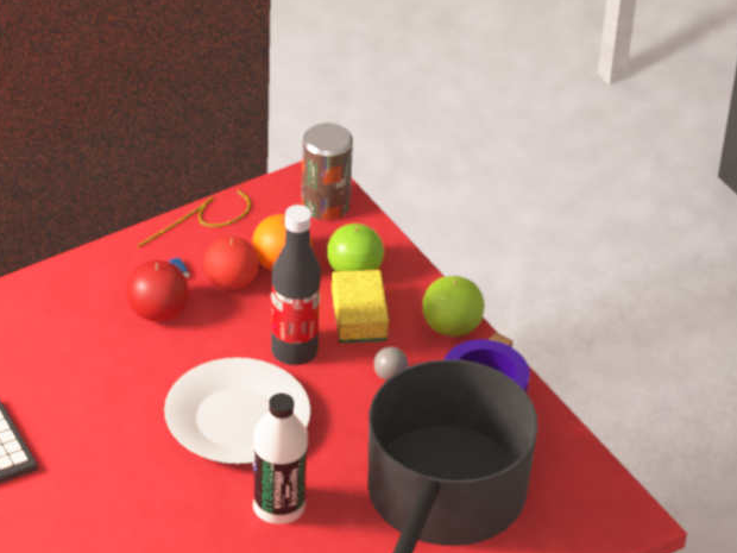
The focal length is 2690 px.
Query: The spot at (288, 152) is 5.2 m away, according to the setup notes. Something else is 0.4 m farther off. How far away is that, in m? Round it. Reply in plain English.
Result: That comes to 5.6 m.
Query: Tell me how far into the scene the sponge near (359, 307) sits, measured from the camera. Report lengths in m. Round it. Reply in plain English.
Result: Depth: 3.7 m.
